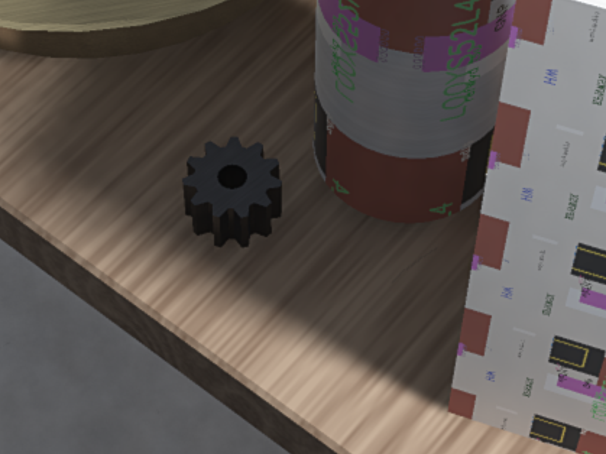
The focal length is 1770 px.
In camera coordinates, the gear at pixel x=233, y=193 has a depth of 59.9 cm.
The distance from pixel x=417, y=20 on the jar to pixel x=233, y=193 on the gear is 11.1 cm.
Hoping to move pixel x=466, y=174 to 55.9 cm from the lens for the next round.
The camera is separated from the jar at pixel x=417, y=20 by 51.8 cm.
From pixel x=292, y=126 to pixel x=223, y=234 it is 5.6 cm.
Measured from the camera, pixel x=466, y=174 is 59.3 cm away.
